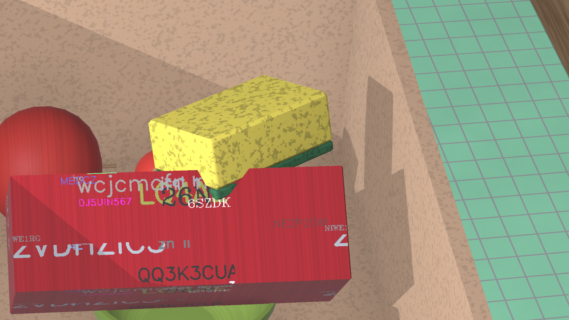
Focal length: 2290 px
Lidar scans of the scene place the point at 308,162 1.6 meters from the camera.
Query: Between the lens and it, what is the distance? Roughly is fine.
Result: 1.6 meters.
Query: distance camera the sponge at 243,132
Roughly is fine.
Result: Roughly 1.4 meters.
